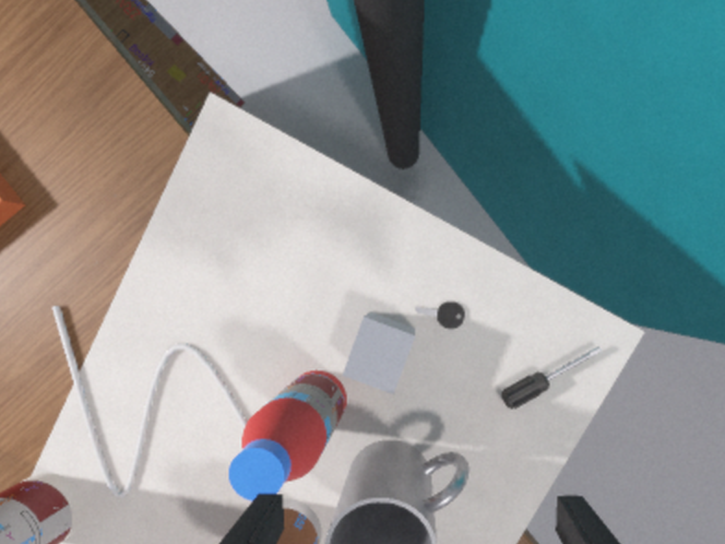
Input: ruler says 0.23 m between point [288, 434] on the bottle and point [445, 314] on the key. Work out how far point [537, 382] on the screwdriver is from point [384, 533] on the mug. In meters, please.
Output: 0.24
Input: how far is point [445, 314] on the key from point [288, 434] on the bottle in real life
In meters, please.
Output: 0.23
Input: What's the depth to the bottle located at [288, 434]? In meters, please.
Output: 0.35
